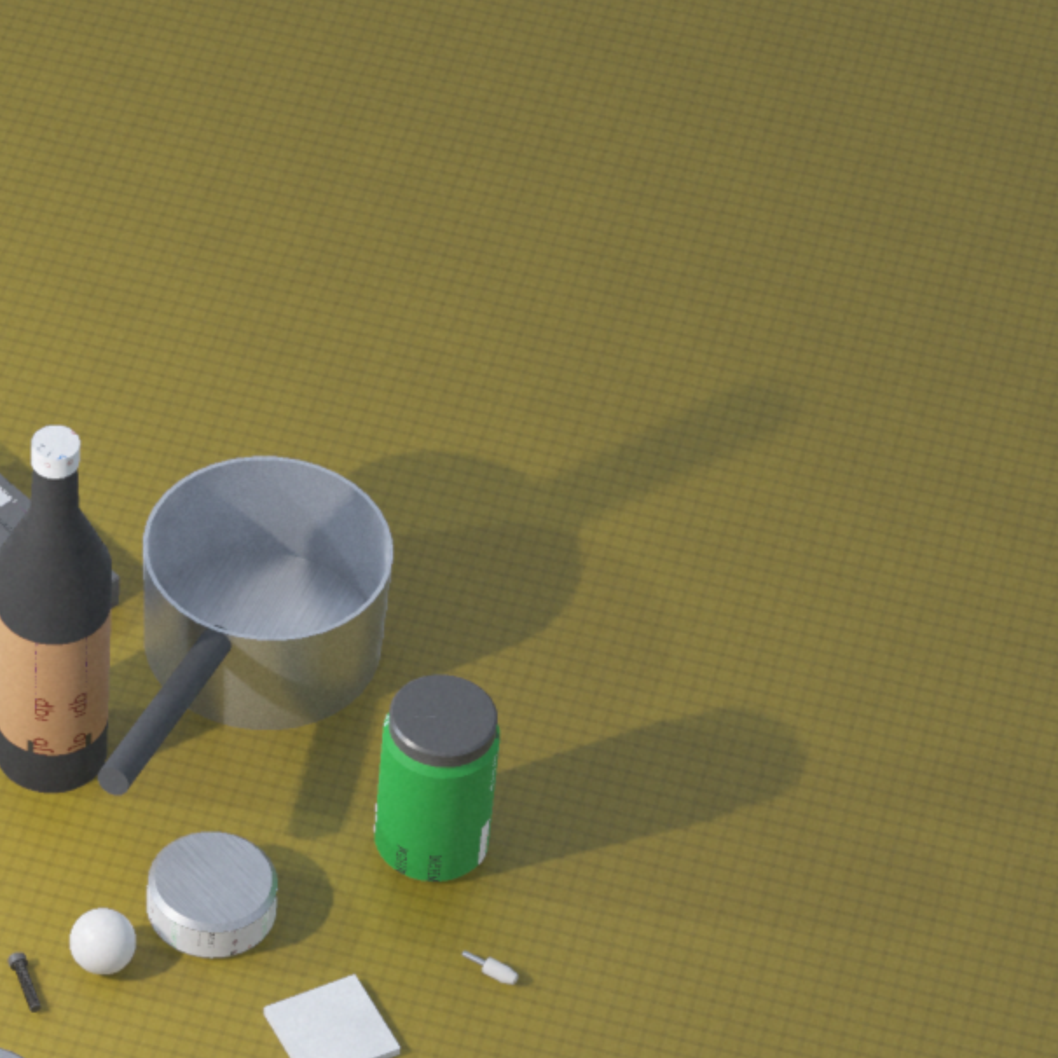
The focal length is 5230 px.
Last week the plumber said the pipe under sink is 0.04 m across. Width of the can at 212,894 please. about 0.08 m
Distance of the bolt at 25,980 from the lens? about 3.4 m
